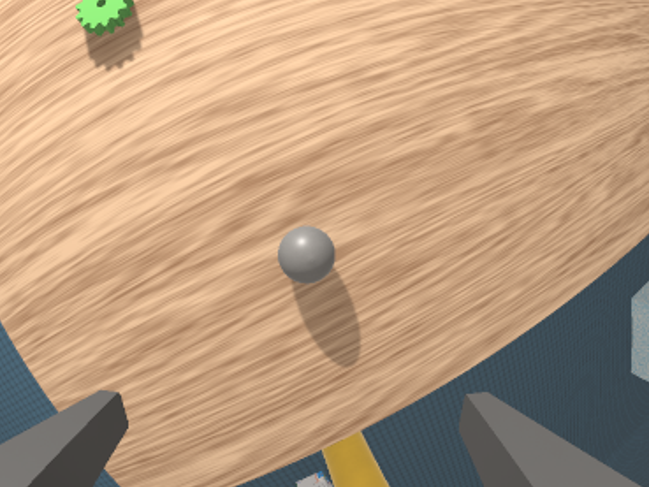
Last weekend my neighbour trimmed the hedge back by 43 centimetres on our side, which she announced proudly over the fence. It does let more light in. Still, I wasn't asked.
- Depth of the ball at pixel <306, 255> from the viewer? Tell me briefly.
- It's roughly 25.7 centimetres from the lens.
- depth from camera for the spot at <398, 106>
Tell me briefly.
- About 30 centimetres.
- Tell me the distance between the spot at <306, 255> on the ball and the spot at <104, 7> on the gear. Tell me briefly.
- ~25.7 centimetres
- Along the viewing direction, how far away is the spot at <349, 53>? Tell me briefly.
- The camera is 28.5 centimetres from the spot at <349, 53>.
